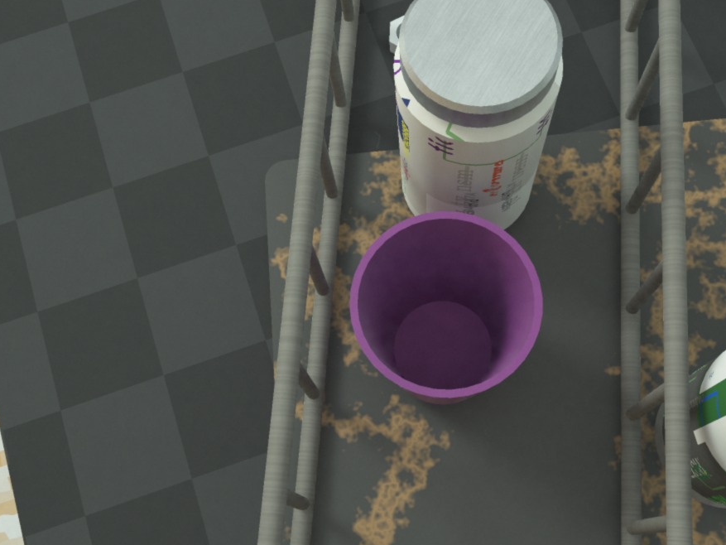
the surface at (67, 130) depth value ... 48.8cm
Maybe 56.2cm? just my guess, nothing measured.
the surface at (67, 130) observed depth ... 48.8cm
